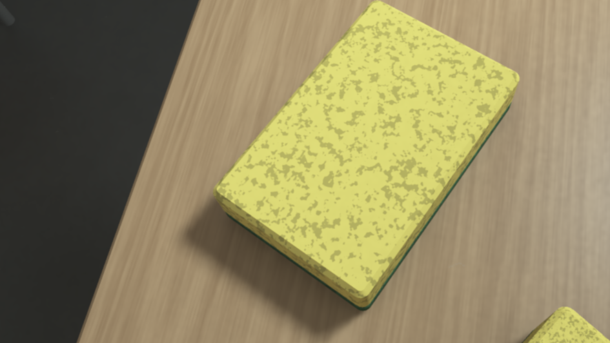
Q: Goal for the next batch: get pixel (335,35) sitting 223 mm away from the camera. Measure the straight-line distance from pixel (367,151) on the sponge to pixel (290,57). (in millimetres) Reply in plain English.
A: Measured point to point, pixel (367,151) on the sponge and pixel (290,57) are 75 mm apart.
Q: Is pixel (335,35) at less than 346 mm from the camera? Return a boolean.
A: True
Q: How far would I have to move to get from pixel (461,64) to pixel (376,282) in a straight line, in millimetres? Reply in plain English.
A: The vector from pixel (461,64) to pixel (376,282) has a length of 94 mm.
